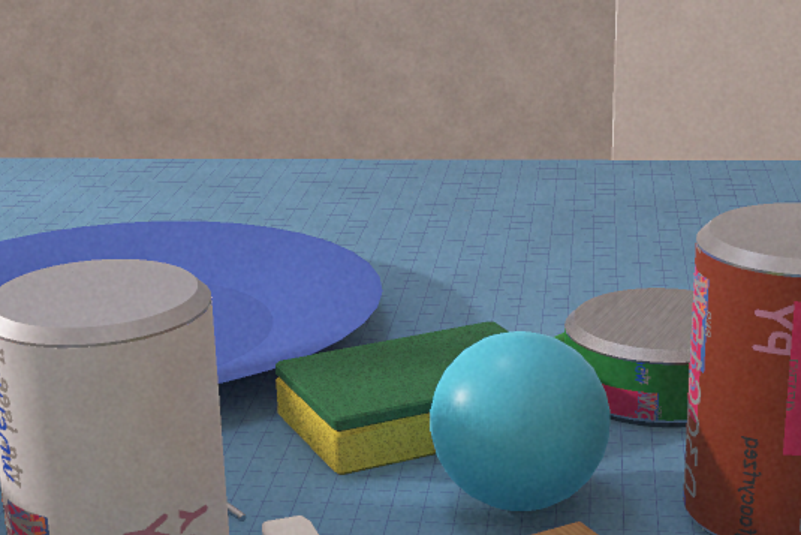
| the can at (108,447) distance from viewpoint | 46.7 centimetres |
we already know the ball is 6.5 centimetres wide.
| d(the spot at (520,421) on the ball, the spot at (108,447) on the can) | 15 centimetres |
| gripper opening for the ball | 6.5 centimetres |
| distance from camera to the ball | 53.5 centimetres |
